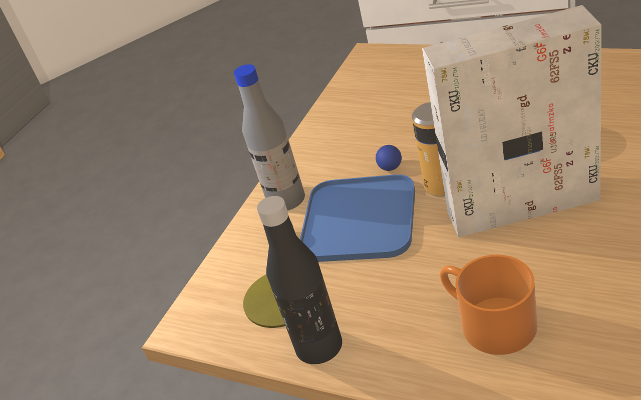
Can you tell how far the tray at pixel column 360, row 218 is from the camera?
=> 113 centimetres.
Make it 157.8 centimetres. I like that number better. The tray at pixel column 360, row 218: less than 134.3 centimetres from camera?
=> Yes.
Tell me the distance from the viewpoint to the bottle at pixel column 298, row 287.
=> 86.4 centimetres.
